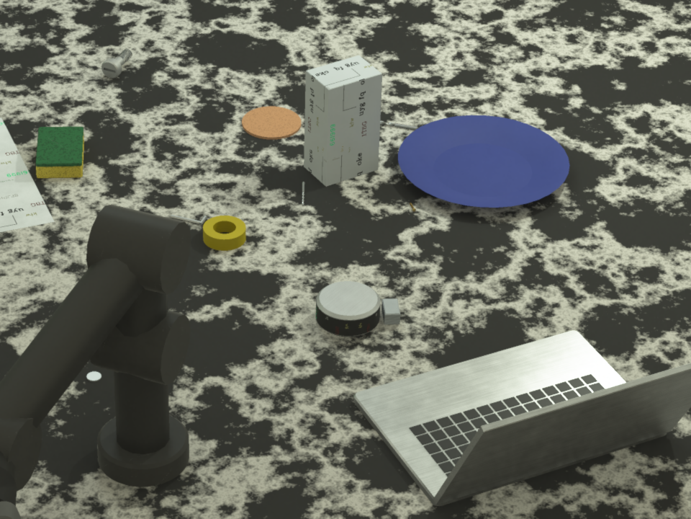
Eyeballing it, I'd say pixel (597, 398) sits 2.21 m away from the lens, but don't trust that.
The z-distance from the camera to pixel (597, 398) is 2.42 m.
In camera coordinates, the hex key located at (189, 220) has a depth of 3.01 m.
